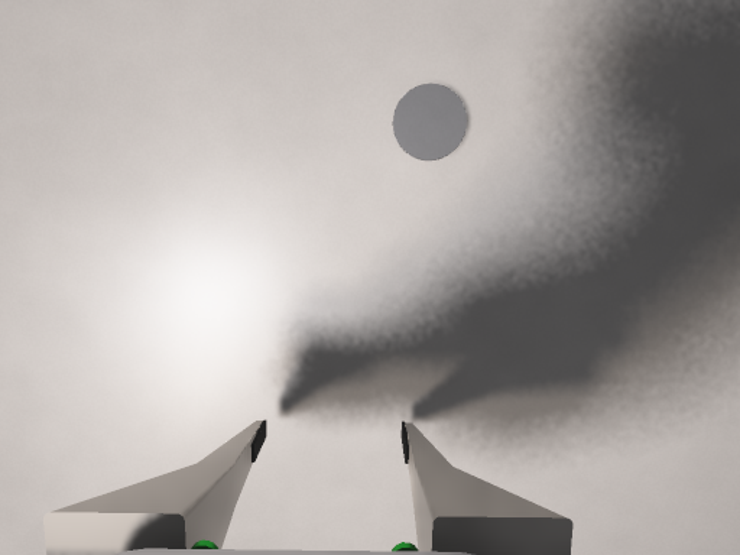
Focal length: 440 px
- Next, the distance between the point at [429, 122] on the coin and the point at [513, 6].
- 4 cm
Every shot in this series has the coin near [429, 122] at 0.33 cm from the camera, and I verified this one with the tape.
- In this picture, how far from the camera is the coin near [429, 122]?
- That 0.33 cm doesn't fit this picture. I'd estimate 13.1 cm.
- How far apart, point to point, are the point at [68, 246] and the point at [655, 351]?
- 19.2 cm
